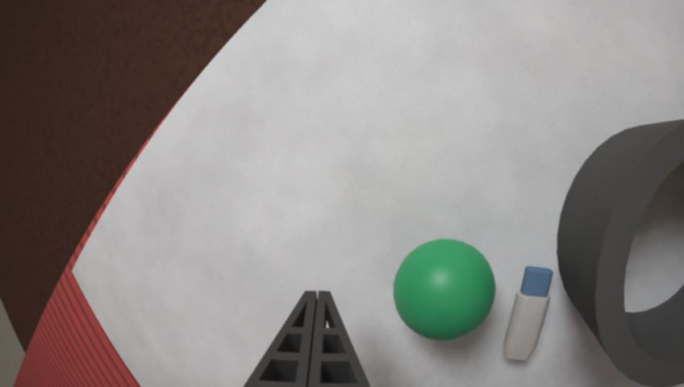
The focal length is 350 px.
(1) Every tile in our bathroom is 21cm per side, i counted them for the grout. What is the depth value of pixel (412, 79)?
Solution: Around 14.3cm.
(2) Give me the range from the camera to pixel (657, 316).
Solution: Around 10.8cm.
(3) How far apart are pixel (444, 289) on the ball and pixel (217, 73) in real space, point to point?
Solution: Around 15.1cm.
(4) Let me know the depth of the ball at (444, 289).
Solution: Around 11cm.
